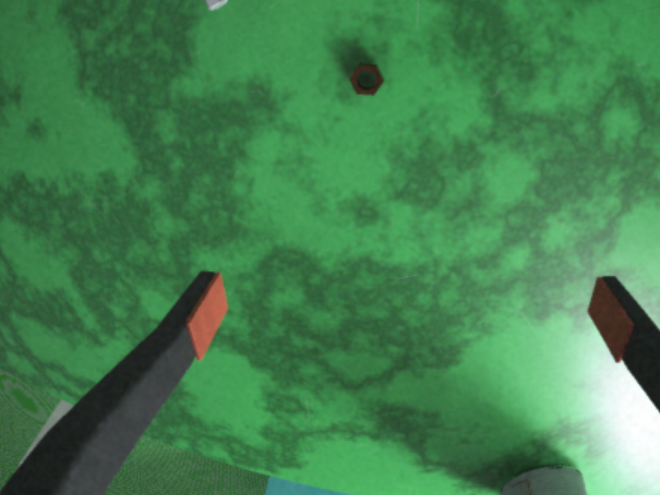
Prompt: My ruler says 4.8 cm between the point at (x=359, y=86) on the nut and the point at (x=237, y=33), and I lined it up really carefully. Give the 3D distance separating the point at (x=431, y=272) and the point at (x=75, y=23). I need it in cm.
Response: It comes to 18.2 cm.

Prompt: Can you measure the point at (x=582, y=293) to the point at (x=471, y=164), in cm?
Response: It comes to 8 cm.

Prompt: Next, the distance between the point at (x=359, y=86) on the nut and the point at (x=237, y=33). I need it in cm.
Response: I get 4.8 cm.

